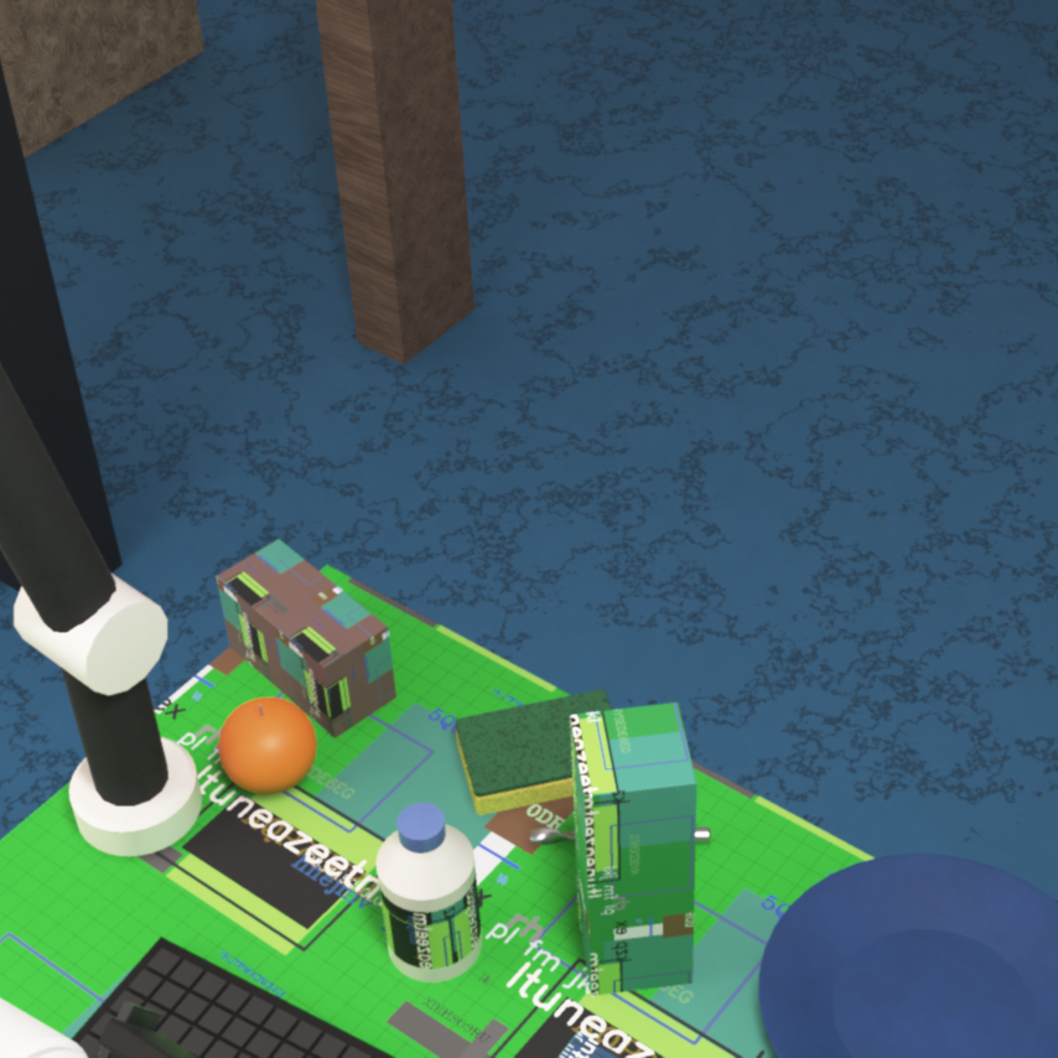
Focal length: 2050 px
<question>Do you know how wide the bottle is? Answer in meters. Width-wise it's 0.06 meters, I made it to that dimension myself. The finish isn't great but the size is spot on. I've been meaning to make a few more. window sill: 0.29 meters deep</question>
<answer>0.06 meters</answer>
